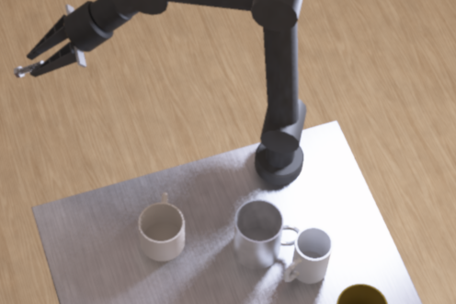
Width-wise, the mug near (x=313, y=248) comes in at 0.07 metres.
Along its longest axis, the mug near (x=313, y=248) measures 0.11 metres.
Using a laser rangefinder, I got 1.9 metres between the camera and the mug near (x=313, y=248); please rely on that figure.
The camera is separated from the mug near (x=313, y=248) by 1.9 metres.
